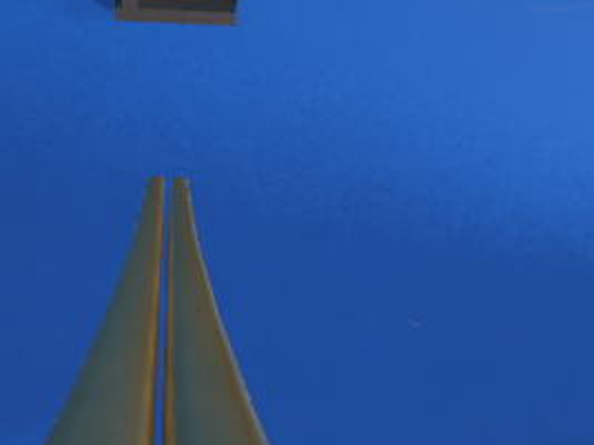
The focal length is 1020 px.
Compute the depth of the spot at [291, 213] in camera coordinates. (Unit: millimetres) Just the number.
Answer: 304
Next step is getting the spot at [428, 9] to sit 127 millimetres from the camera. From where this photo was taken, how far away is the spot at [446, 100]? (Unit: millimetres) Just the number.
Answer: 275
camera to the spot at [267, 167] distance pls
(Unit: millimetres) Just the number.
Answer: 291
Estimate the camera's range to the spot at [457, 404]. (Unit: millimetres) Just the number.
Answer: 370
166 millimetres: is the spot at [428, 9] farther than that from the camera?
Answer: Yes
